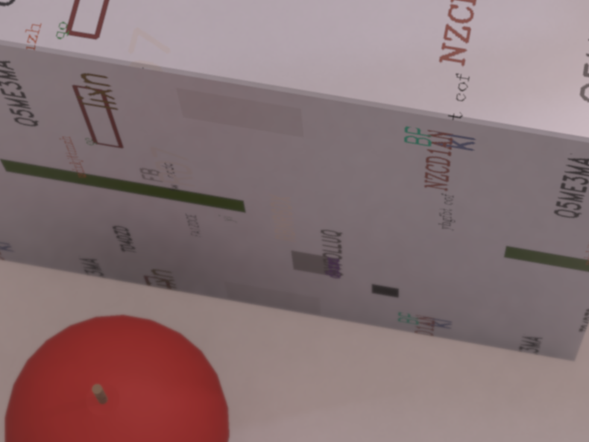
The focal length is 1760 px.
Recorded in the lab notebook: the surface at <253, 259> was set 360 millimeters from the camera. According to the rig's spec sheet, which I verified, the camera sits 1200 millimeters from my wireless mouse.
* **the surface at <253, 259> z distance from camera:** 360 millimeters.
